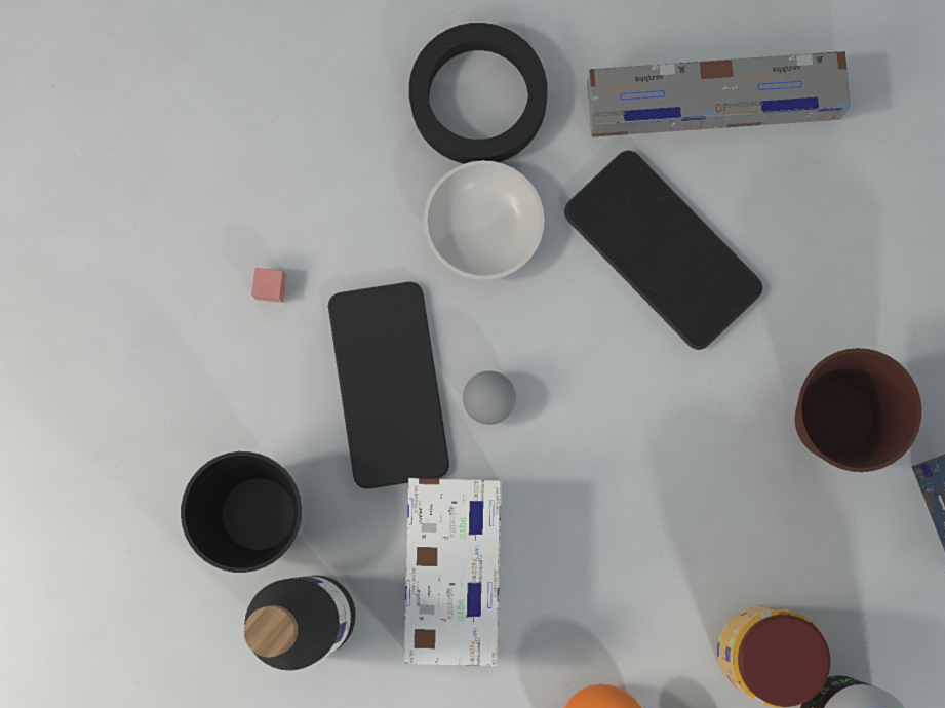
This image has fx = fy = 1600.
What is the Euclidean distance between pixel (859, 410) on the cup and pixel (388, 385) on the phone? 14 in.
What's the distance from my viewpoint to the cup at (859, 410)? 47.3 in.
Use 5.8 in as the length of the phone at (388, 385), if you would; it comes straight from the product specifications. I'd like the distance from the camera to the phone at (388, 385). 46.8 in.
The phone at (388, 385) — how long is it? 5.8 in.
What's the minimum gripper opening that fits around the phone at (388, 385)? 2.8 in.
